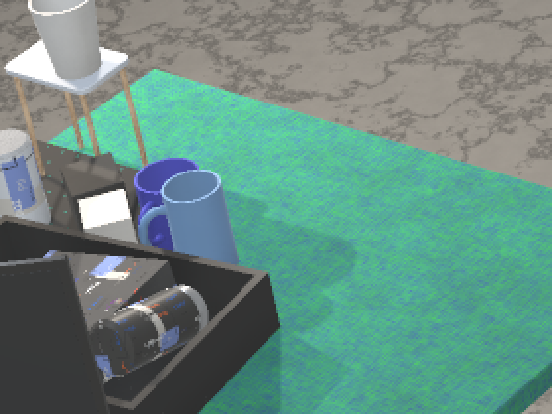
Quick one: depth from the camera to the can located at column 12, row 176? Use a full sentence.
The distance from the camera to the can located at column 12, row 176 is 2.98 m.
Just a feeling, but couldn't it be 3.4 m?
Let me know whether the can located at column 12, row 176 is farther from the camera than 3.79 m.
no
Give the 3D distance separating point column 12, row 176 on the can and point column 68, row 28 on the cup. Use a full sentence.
In the real scene, point column 12, row 176 on the can and point column 68, row 28 on the cup are separated by 0.19 m, point to point.
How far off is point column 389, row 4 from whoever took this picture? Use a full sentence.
Point column 389, row 4 is at a depth of 5.36 m.
